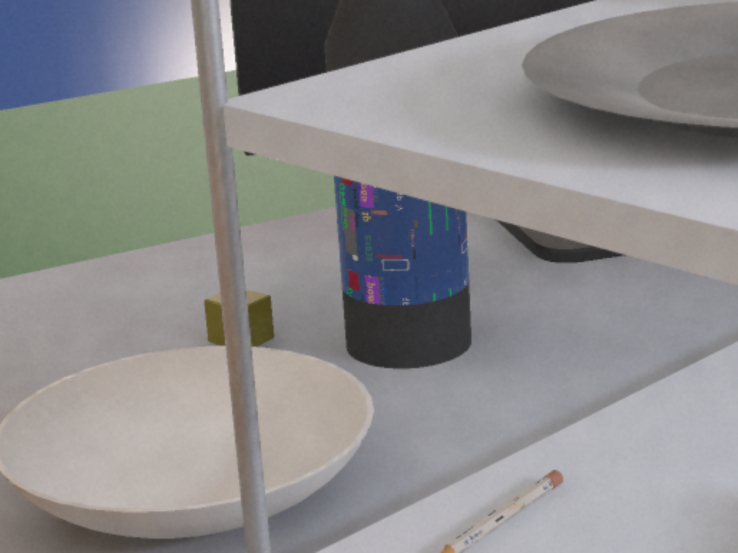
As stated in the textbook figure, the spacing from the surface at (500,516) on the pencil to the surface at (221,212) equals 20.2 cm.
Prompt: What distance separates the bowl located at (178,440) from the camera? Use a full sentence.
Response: Measured from the camera, the bowl located at (178,440) is 89.7 cm away.

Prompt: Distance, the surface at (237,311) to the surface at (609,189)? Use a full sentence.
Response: From the surface at (237,311) to the surface at (609,189) it is 20.9 cm.

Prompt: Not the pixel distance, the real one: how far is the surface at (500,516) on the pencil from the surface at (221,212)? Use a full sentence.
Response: As the crow flies, the surface at (500,516) on the pencil to the surface at (221,212) is 20.2 cm.

